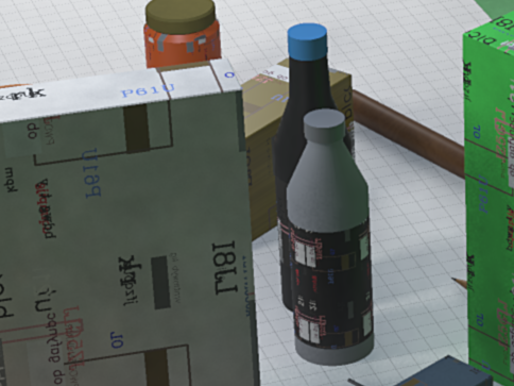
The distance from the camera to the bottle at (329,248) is 2.1 metres.
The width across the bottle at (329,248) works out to 0.06 metres.
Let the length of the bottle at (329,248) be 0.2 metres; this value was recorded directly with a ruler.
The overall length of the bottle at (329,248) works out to 0.2 metres.
